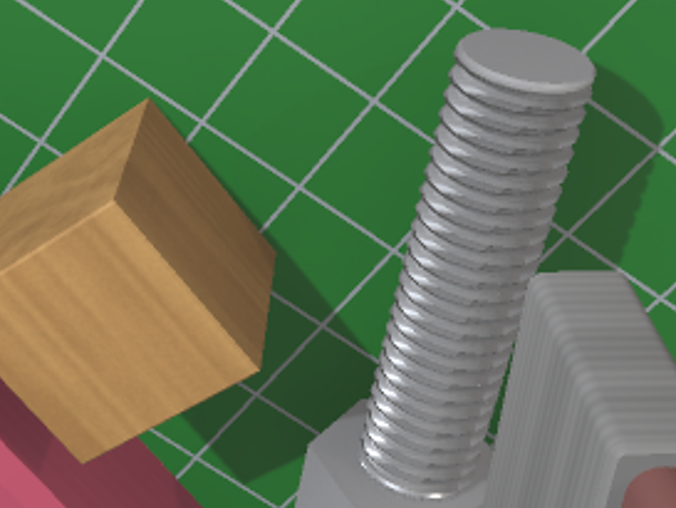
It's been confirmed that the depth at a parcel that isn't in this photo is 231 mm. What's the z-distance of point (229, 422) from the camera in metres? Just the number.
0.255
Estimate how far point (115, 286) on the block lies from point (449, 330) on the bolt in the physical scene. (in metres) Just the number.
0.052
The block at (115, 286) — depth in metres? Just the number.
0.198
